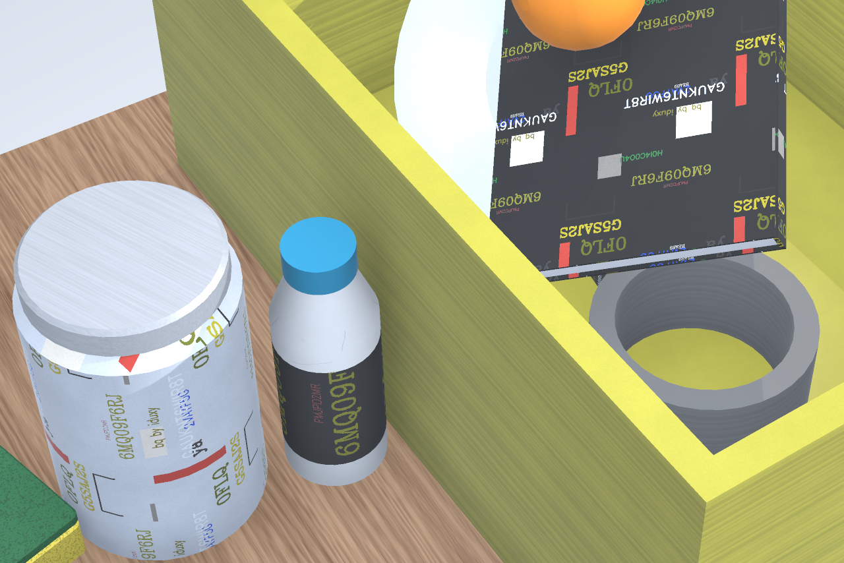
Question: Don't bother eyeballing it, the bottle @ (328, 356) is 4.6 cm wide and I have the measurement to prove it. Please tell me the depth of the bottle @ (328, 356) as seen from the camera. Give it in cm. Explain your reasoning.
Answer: Real size = 4.6 cm (your figure)
Edges: (274, 357), (381, 345)
Apparent size = sqrt((381 - 274)^2 + (357 - 345)^2) = 108 px
Focal length ≈ 1990 px
Depth = focal length * real size / apparent size = 1990 * 4.6 / 108 = 84.8 cm
